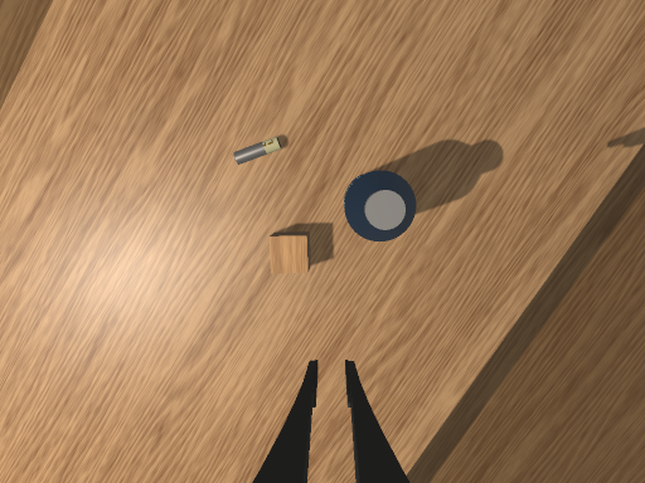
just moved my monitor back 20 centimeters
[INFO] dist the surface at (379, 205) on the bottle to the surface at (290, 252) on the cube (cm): 15
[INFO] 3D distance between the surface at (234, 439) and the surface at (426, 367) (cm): 24
